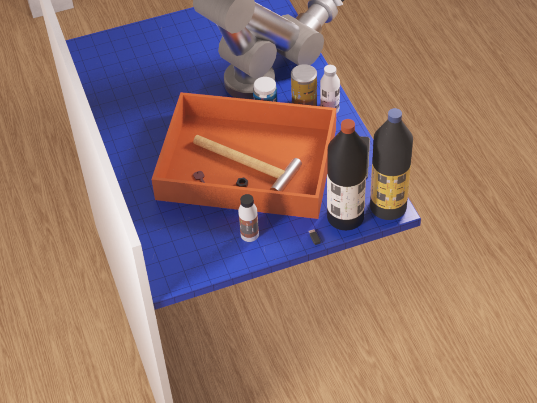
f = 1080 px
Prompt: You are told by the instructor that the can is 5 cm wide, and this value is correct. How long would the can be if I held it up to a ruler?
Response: 8 cm.

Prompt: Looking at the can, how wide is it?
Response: 5 cm.

